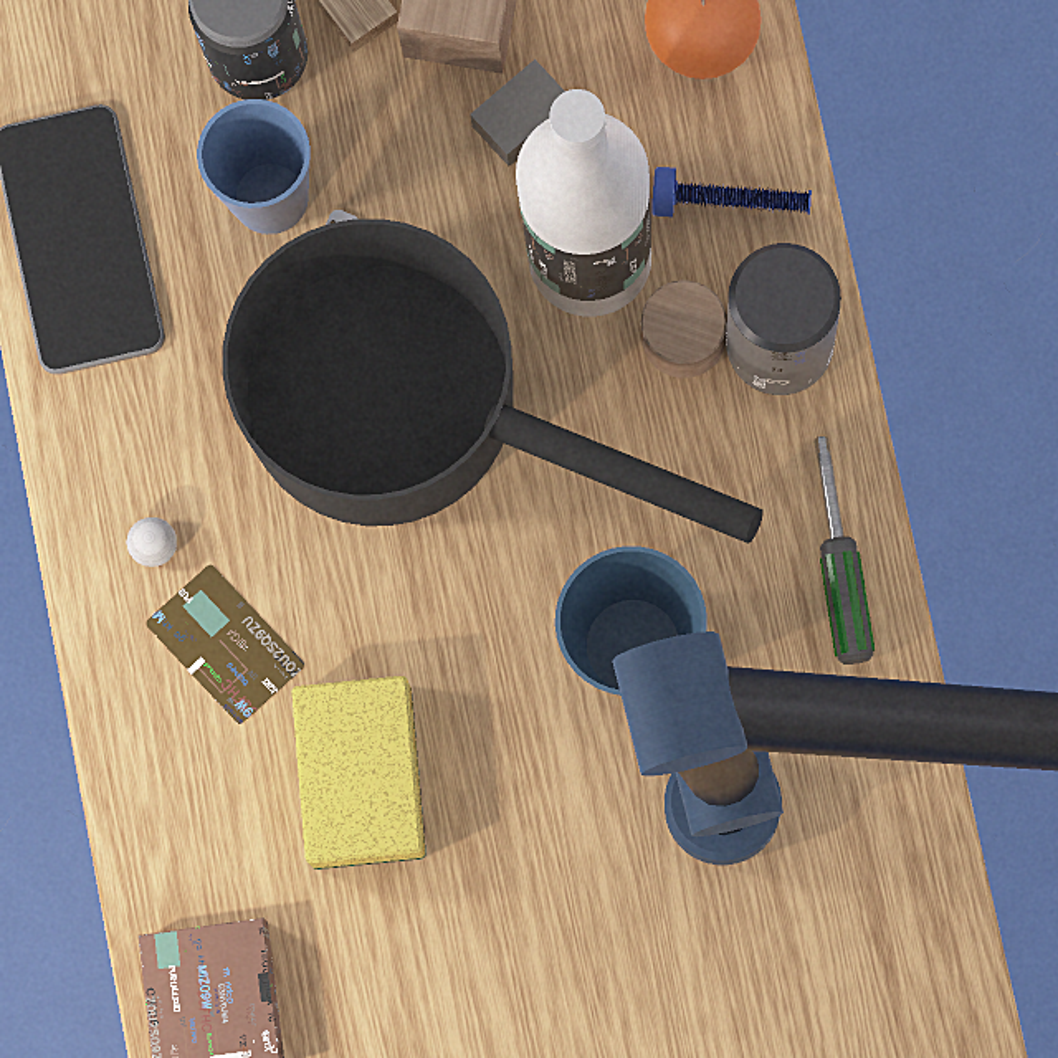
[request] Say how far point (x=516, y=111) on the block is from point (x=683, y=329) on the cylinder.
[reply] ~0.17 meters
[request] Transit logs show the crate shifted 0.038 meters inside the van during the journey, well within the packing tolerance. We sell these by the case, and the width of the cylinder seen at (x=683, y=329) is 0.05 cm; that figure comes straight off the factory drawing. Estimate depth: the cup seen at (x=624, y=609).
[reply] ~2.44 meters
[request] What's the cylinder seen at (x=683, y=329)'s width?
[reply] Roughly 0.05 meters. The 0.05 cm figure must have the wrong number or unit.
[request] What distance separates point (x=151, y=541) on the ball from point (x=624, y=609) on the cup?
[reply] ~0.29 meters
